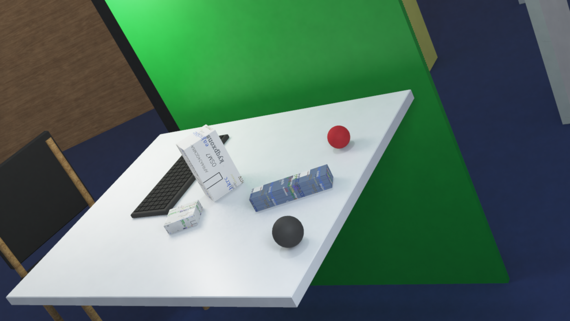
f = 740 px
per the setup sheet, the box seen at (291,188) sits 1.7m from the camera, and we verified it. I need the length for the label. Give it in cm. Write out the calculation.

Distance from the camera = 170.0 cm (from the question)
Edge pixels: (250, 201), (332, 175)
Size in pixels = √((332 − 250)² + (201 − 175)²) = 86 px
Real size = distance from the camera × size in pixels ÷ focal length = 170.0 × 86 ÷ 740 = 19.8 cm
